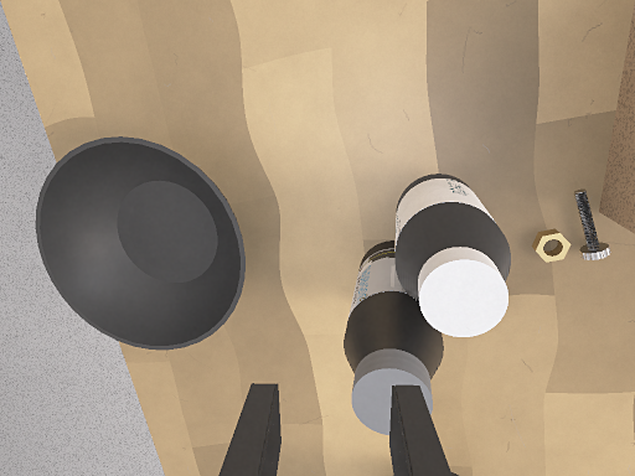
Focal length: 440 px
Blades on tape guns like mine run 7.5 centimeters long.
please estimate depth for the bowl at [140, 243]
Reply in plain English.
Along the camera's viewing axis, the bowl at [140, 243] is 30 centimeters out.
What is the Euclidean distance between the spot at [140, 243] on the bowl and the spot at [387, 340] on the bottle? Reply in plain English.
Straight-line distance, the spot at [140, 243] on the bowl to the spot at [387, 340] on the bottle: 19.6 centimeters.
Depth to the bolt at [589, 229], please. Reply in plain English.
Relative to the camera, the bolt at [589, 229] sits at a depth of 24.1 centimeters.
